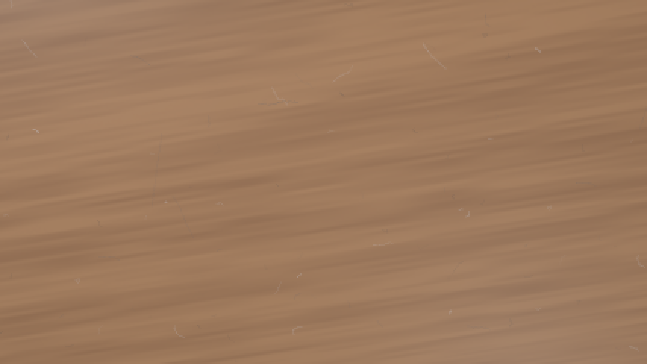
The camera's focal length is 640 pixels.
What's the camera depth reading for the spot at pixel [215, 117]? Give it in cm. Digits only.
17.2

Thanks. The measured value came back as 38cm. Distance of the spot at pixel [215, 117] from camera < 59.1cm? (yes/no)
Yes

